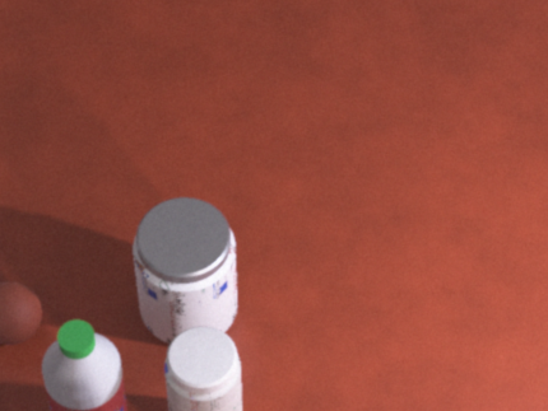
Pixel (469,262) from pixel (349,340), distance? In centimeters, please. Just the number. 14
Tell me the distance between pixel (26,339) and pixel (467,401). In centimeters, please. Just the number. 40
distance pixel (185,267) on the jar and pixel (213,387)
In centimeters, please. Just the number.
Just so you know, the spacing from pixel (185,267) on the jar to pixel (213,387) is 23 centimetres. 23
